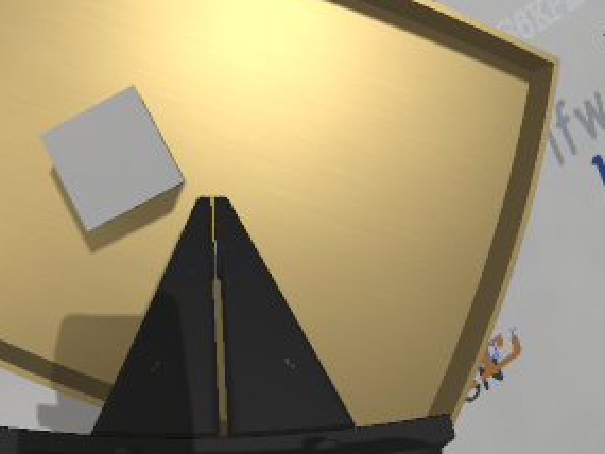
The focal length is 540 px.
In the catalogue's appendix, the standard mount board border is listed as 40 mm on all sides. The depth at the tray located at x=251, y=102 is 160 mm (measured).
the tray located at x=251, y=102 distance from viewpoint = 160 mm
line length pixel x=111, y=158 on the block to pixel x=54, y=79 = 44 mm
